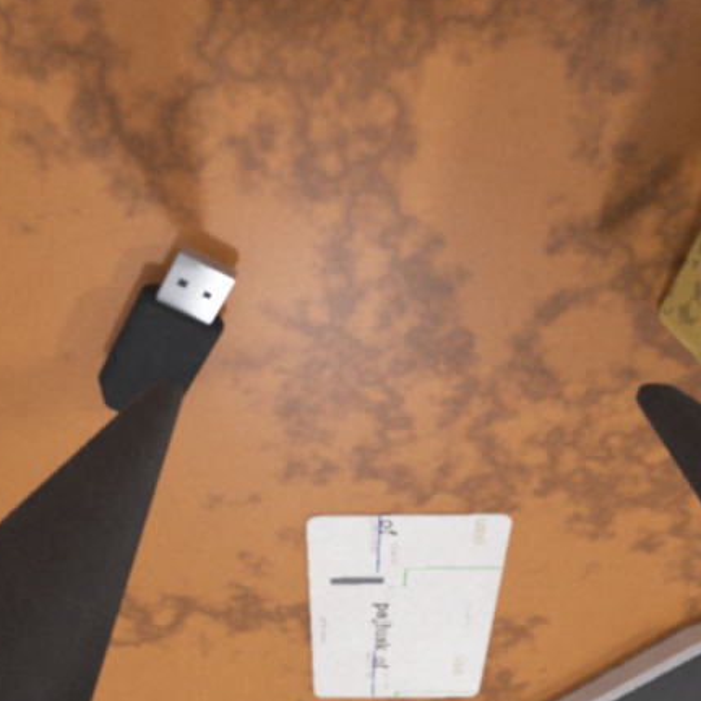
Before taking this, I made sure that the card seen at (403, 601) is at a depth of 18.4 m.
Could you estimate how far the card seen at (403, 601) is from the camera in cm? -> It looks closer to 18.4 cm, so I'd double-check that 18.4 m.
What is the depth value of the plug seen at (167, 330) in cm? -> 12.1 cm
